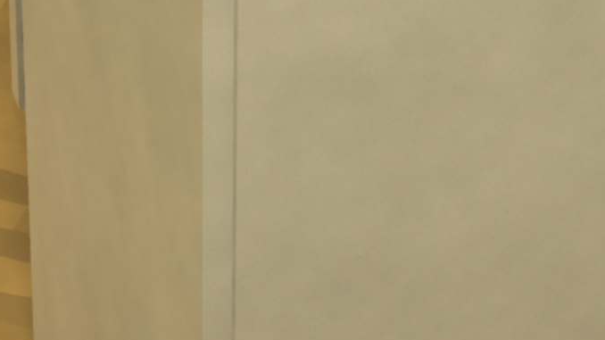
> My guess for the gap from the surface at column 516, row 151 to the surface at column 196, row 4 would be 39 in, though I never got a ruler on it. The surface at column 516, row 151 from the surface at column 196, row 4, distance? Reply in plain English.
Measured point to point, the surface at column 516, row 151 and the surface at column 196, row 4 are 3.9 in apart.
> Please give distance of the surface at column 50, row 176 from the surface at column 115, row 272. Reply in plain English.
The direct distance between the surface at column 50, row 176 and the surface at column 115, row 272 works out to 3.7 in.
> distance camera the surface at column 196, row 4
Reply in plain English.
The range from the camera to the surface at column 196, row 4 is 33.5 in.
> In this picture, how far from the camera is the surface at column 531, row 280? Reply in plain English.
The distance between the lens and the surface at column 531, row 280 is 36.2 in.
